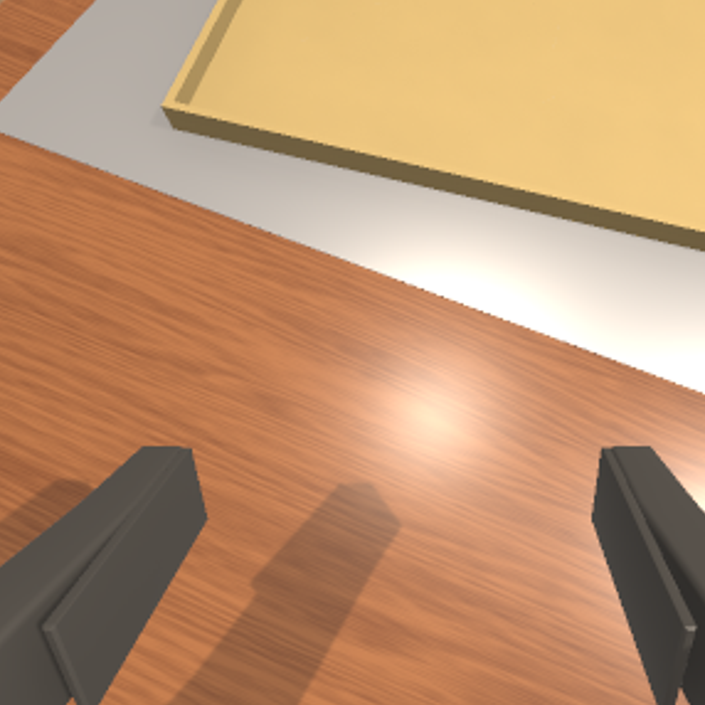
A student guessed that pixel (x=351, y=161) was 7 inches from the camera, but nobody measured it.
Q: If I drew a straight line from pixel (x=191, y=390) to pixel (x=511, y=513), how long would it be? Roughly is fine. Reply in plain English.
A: Close to 4 inches.
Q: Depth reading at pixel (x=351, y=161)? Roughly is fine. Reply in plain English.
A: I'd estimate 8 inches.
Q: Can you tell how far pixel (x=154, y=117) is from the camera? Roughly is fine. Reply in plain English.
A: About 9 inches from the camera.
